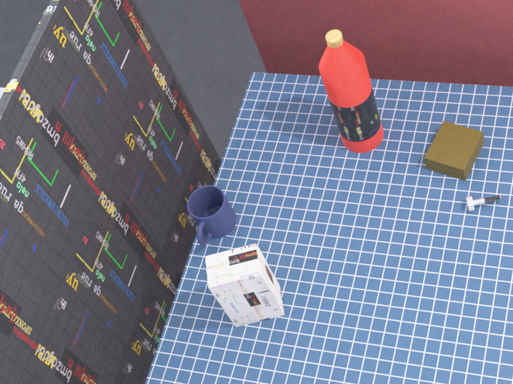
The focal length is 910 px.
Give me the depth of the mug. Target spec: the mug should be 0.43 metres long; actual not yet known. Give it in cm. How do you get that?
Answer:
Real size ≈ 10.9 cm
Opposite edges: (198, 188), (221, 237)
Apparent size = √((221 - 198)² + (237 - 188)²) = 54 px
Distance = focal length × real size / apparent size = 910 × 10.9 / 54 = 183.7 cm
